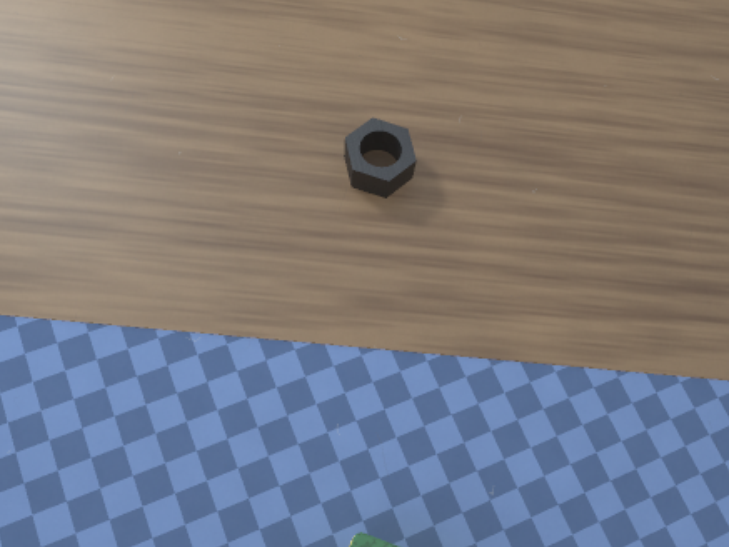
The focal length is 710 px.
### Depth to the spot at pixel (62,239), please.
approximately 342 millimetres

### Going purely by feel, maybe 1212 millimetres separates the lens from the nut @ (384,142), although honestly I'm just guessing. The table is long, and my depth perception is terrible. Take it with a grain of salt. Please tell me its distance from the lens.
approximately 365 millimetres

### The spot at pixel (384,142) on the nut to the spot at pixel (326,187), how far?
approximately 38 millimetres

